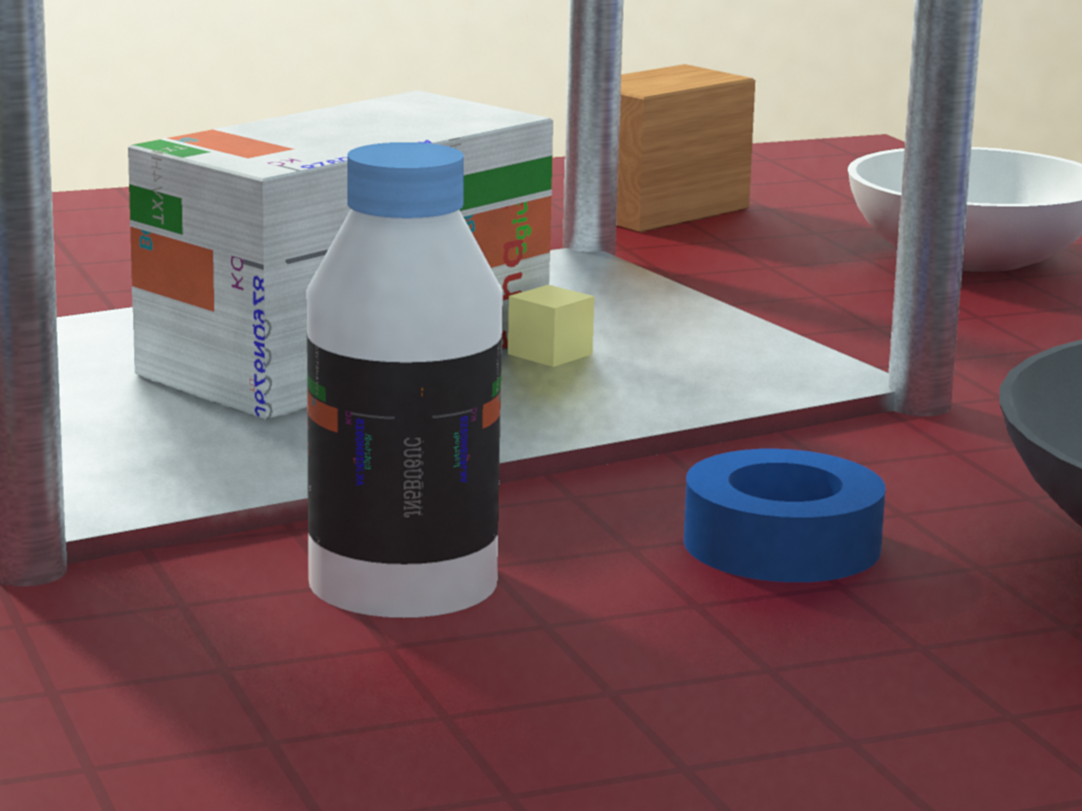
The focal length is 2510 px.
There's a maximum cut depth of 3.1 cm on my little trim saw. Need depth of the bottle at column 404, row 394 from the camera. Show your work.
Real size ≈ 5.0 cm
Edge pixels: (307, 379), (500, 379)
Size in the image = 500 - 307 = 193 px
Depth = focal length · real size / size in the image = 2510 · 5.0 / 193 = 65.0 cm
